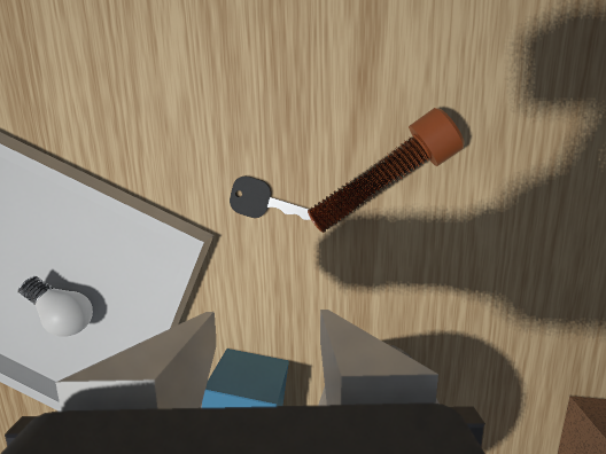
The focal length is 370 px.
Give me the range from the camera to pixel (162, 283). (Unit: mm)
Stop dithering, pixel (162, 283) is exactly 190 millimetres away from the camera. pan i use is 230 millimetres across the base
190
